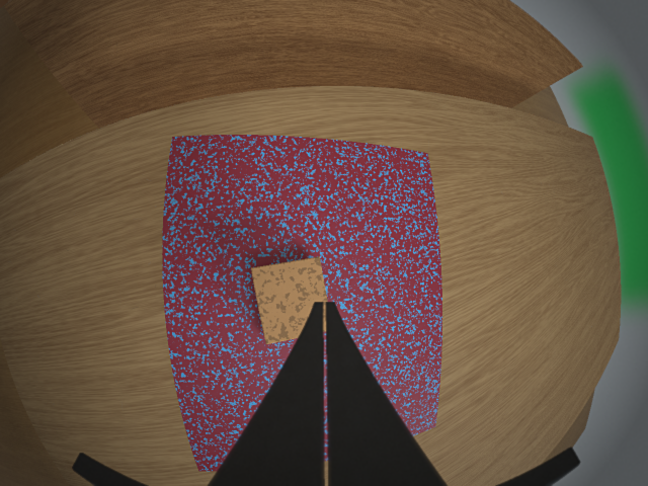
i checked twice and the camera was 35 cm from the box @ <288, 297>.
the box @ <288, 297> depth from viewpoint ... 35 cm.
